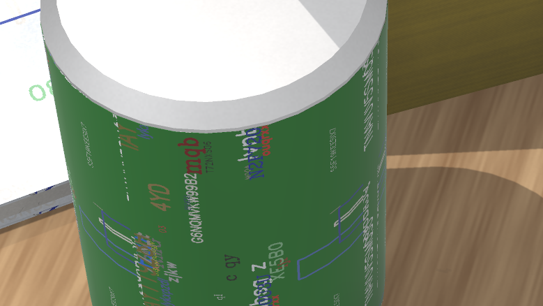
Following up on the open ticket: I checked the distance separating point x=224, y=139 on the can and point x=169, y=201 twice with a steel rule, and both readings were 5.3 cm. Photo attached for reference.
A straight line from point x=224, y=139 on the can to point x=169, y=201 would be 5.3 cm long.
